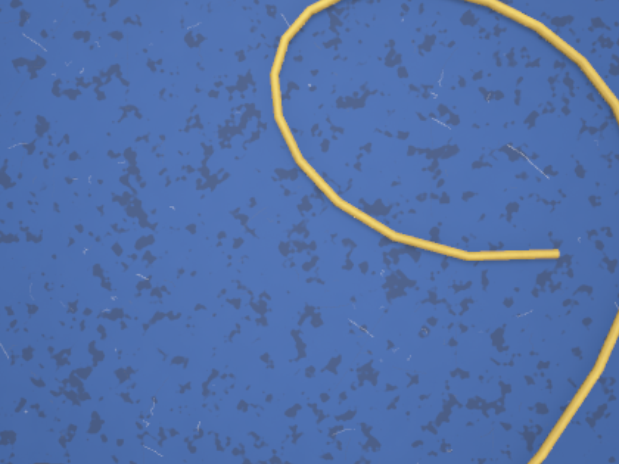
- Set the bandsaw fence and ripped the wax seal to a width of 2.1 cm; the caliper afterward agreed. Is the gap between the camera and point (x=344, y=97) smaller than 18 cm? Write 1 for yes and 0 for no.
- 0
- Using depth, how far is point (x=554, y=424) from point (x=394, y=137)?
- 12.3 cm.
